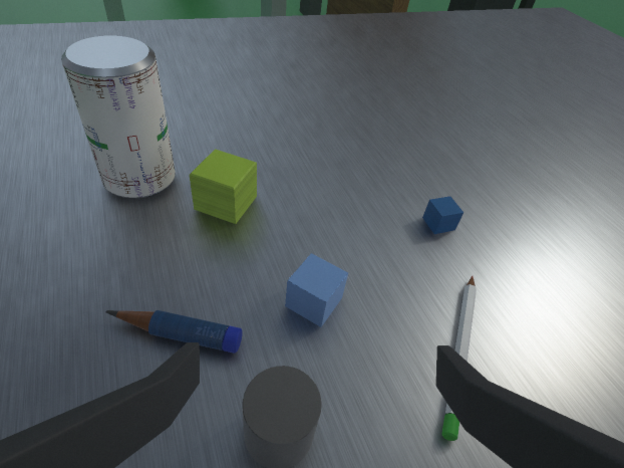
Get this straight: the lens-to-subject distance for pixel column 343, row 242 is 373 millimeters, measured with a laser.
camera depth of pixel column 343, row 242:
373 millimeters.
